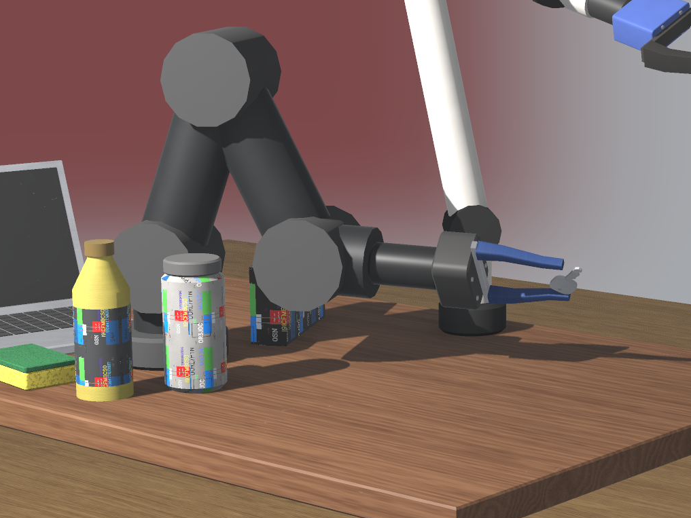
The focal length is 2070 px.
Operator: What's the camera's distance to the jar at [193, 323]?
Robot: 210 centimetres
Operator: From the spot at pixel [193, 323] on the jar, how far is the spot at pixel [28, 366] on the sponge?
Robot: 18 centimetres
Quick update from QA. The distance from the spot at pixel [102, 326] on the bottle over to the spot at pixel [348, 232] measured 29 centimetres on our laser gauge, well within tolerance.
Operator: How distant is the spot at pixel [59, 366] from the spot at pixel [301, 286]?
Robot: 27 centimetres
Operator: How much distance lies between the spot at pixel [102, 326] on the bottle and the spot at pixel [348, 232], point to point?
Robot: 29 centimetres
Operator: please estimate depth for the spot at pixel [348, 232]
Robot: 219 centimetres
